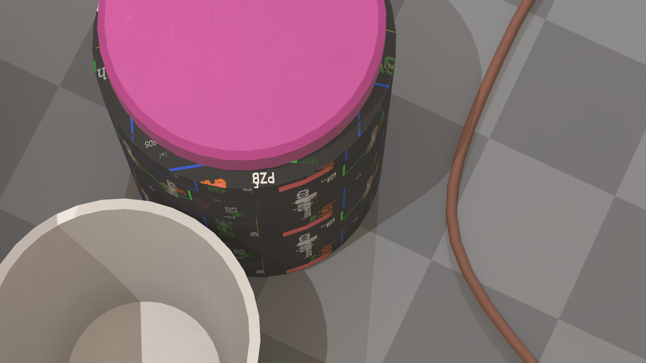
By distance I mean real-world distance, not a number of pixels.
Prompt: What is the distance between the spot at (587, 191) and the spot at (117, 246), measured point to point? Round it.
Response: It comes to 16 cm.

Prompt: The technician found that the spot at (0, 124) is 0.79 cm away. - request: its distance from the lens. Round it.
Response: I think there's been a mix-up: it looks like 68 cm, not 0.79 cm.

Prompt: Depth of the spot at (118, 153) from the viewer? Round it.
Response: About 68 cm from the camera.

